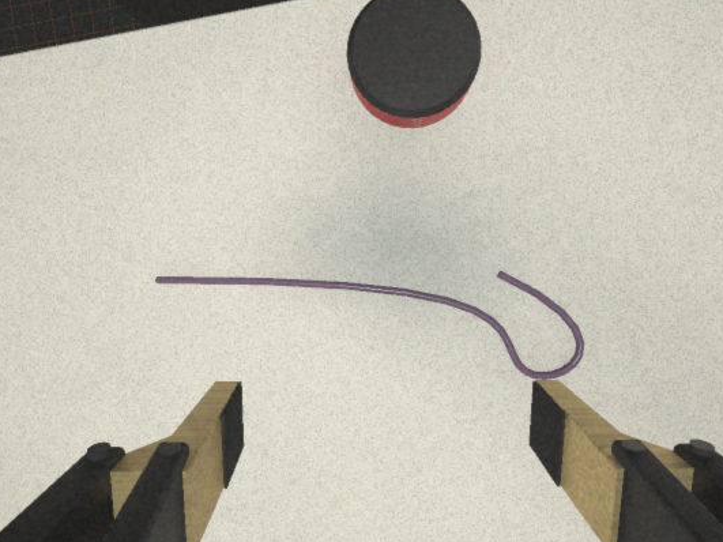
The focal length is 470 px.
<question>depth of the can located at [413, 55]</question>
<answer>28.5 centimeters</answer>
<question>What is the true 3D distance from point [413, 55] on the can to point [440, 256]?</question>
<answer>13.4 centimeters</answer>
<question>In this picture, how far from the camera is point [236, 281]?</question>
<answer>33.2 centimeters</answer>
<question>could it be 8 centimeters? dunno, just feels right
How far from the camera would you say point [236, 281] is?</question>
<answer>33.2 centimeters</answer>
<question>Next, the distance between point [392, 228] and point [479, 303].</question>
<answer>8 centimeters</answer>
